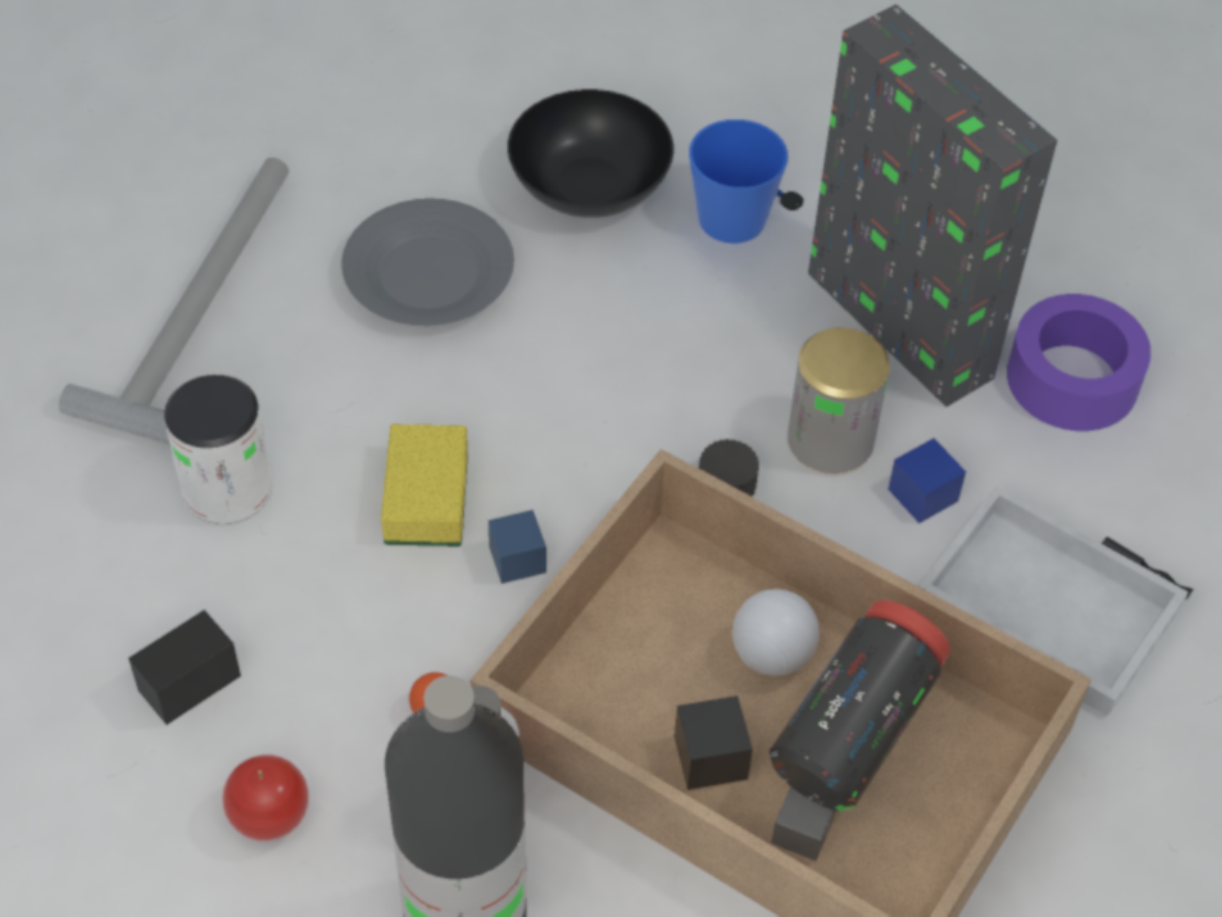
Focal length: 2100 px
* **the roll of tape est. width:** 0.11 meters
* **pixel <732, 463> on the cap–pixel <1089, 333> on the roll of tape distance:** 0.35 meters
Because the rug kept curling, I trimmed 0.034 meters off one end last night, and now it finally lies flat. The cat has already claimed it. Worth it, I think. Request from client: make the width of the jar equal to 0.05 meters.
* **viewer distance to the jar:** 1.49 meters
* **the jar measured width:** 0.07 meters
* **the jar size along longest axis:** 0.16 meters
